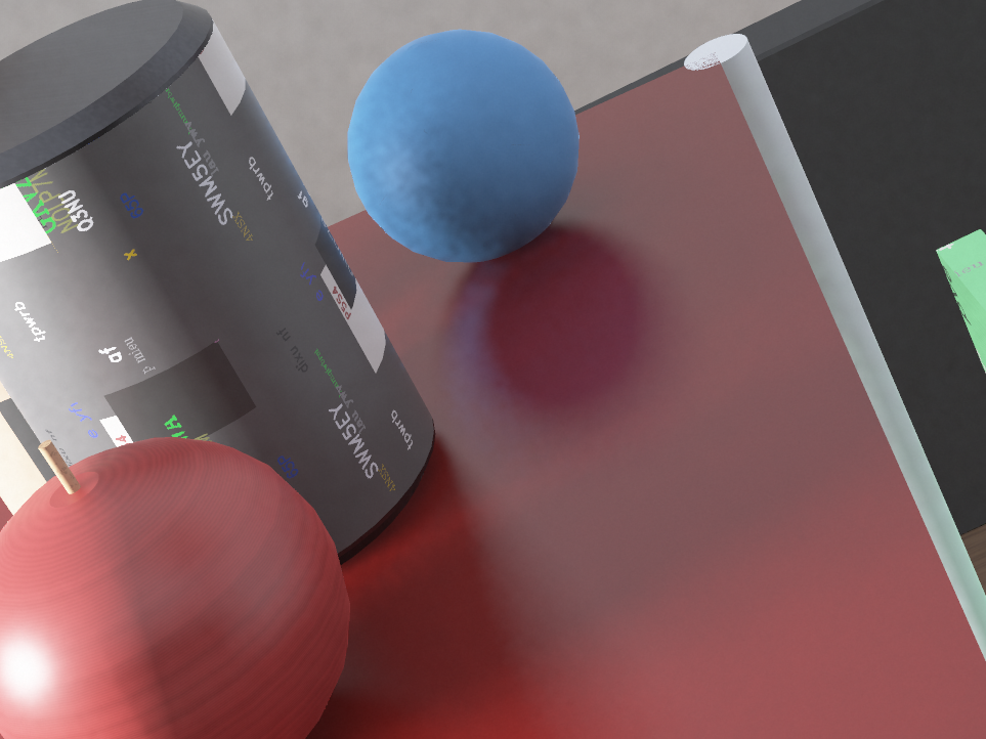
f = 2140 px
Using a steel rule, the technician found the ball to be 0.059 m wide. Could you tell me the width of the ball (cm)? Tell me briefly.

The stated value is 5.9 centimeters.

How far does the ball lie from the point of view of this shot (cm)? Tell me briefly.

It's 53.3 centimeters away.

